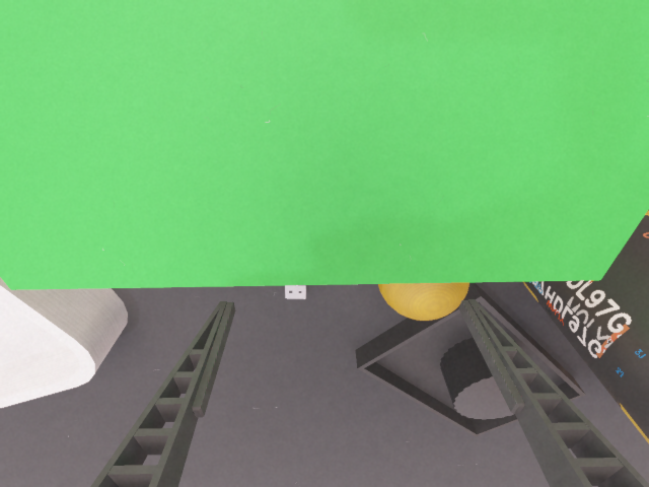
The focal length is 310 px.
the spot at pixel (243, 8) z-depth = 5.8 centimetres
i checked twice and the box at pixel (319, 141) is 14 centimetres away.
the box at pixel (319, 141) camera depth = 14 centimetres
